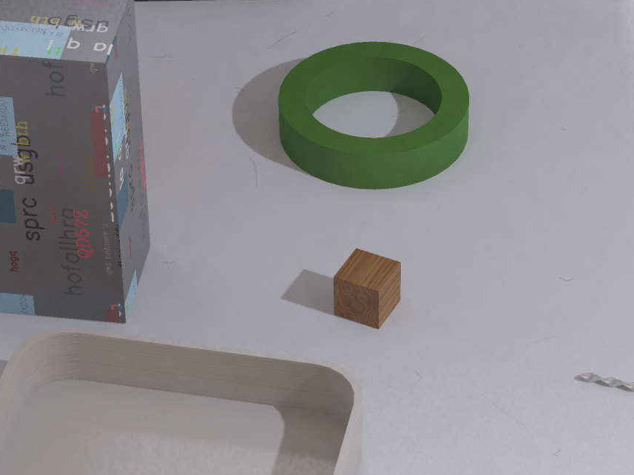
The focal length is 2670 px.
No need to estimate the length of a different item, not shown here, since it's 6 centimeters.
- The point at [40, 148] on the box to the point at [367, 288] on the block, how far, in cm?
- 18 centimeters
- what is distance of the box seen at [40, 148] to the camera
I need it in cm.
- 131 centimeters
